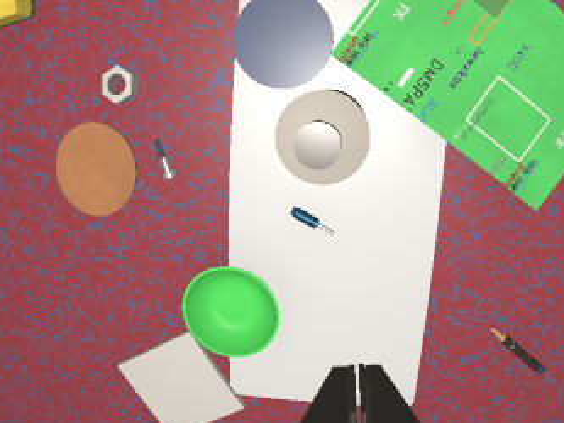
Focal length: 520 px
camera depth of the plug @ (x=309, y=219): 48.7 centimetres
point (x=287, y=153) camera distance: 35.7 centimetres
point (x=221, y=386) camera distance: 55.2 centimetres
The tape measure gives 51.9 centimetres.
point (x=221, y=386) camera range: 51.9 centimetres
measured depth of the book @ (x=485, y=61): 39.5 centimetres
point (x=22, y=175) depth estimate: 50.2 centimetres
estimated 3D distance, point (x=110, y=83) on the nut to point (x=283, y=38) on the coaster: 16.7 centimetres
